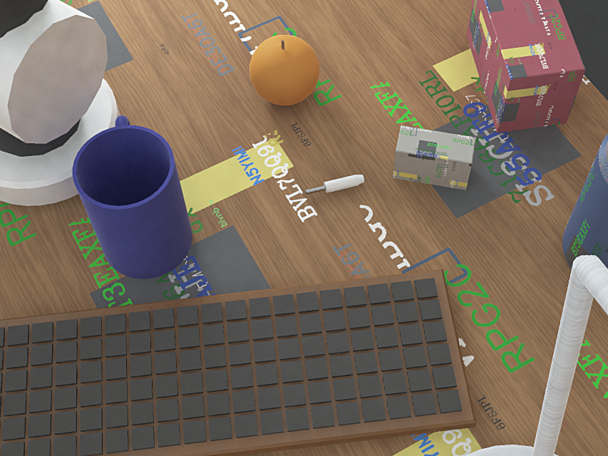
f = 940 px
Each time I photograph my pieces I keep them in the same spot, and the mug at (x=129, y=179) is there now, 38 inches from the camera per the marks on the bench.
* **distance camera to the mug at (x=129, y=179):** 38 inches
